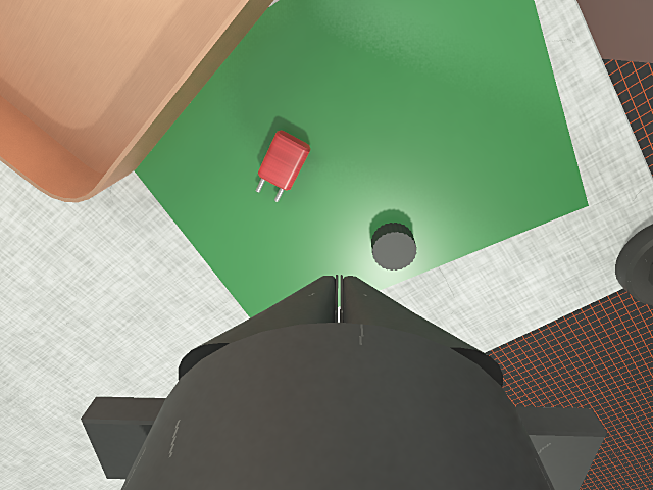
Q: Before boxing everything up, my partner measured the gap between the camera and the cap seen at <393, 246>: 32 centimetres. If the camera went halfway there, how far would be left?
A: Going by the figure you gave, it's 16 centimetres.
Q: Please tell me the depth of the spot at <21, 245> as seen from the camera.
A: Depth: 36.4 centimetres.
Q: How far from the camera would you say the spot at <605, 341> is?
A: That's 112.5 centimetres.
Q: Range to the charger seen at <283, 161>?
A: 29.3 centimetres.
